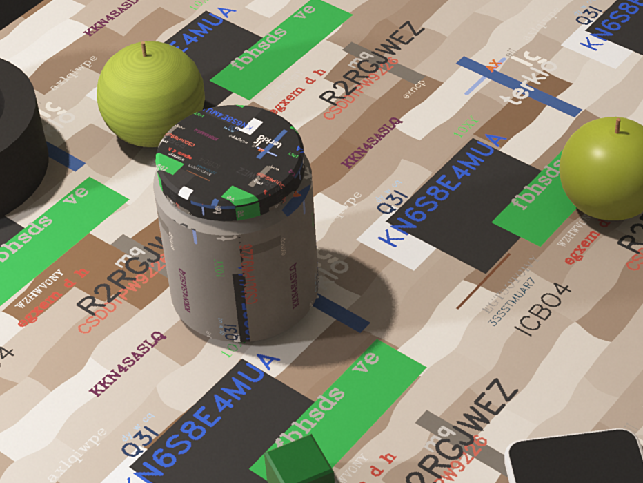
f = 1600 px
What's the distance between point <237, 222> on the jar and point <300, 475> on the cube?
13.5 cm
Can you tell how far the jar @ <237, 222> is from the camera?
83.7 cm
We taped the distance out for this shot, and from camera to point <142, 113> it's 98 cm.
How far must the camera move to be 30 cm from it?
68 cm
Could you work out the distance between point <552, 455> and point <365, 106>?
30.4 cm
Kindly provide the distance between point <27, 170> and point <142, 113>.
7.9 cm
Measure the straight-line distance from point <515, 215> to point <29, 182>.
29.9 cm
